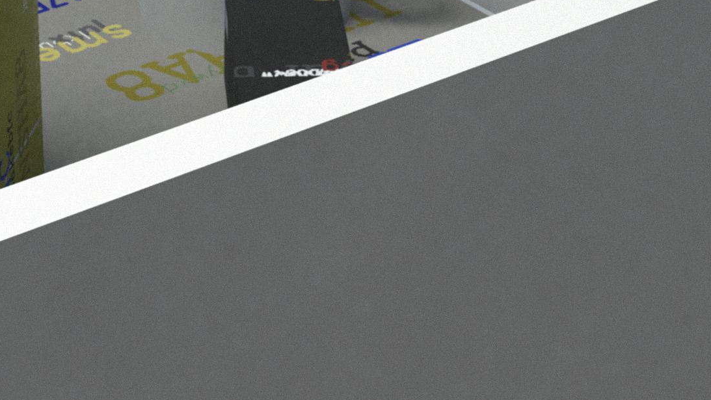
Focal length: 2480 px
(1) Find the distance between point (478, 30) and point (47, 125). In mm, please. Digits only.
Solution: 310
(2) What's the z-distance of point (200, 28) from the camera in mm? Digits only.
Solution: 1005
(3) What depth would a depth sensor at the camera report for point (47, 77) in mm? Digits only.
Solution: 988
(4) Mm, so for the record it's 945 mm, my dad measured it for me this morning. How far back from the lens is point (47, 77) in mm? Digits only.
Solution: 945
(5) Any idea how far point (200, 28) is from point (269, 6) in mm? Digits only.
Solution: 49
